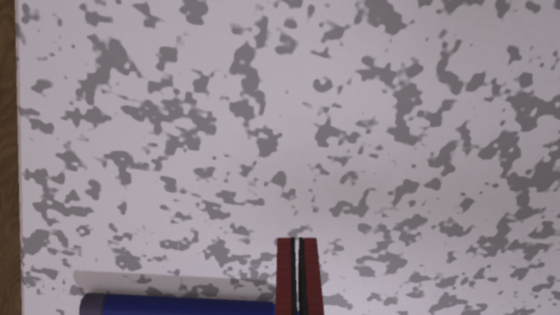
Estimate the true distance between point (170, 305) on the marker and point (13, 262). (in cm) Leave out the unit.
57.1

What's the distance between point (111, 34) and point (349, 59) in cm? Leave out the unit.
7.3

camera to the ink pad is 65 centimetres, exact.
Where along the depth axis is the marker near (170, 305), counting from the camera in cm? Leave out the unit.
17.8

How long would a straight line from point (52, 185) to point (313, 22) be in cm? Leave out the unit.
10.9

